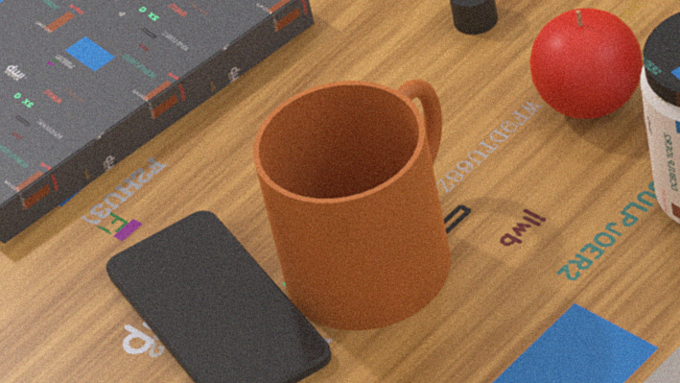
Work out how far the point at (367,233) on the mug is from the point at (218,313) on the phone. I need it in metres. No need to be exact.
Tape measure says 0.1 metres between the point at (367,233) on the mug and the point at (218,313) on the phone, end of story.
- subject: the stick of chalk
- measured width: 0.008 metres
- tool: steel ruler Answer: 0.1 metres.
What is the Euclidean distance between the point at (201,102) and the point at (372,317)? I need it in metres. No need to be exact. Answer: 0.2 metres.
